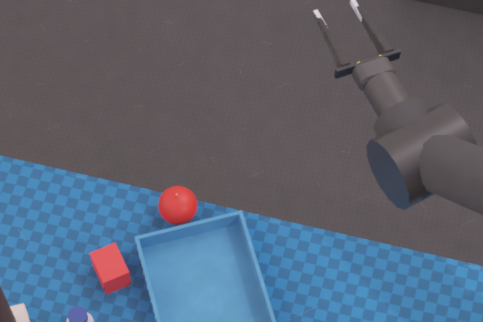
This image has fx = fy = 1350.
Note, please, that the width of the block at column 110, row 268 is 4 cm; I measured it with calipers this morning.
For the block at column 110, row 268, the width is 4 cm.
